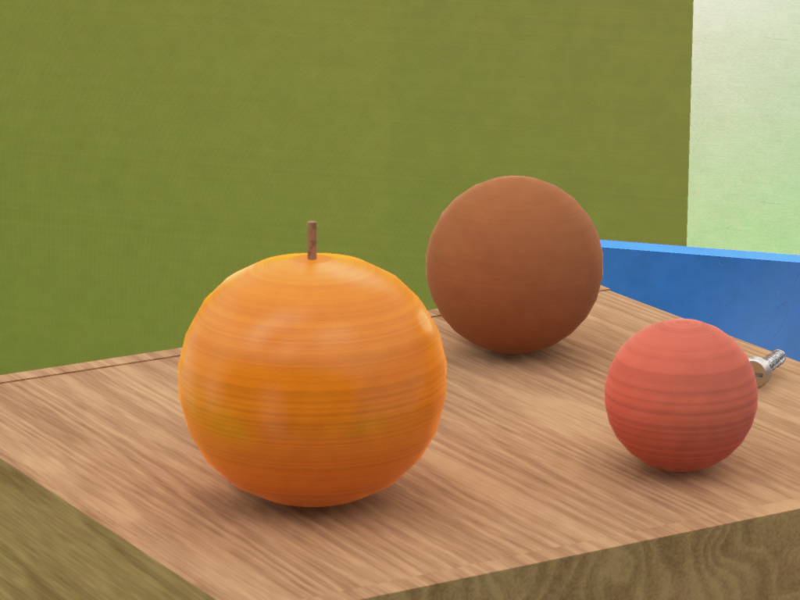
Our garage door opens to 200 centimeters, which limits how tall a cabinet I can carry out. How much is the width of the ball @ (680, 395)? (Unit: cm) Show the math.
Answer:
Distance from the camera ≈ 81.1 cm
Opposite edges: (605, 395), (757, 395)
Apparent size = 757 − 605 = 152 px
Focal length ≈ 2930 px
Real size = distance from the camera × apparent size ÷ focal length = 81.1 × 152 ÷ 2930 = 4.2 cm
